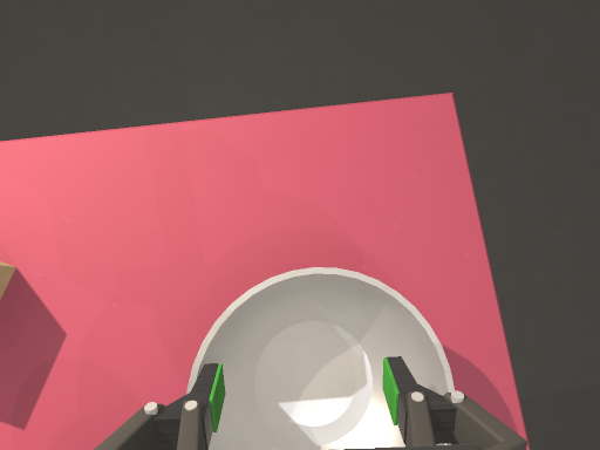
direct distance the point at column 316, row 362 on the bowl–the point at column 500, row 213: 110.8 cm
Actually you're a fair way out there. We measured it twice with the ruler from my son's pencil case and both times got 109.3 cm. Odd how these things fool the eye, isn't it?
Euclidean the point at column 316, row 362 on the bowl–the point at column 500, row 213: 109.3 cm
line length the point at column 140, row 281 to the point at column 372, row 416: 14.6 cm
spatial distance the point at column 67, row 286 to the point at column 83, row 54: 117 cm
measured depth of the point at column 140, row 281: 22.2 cm
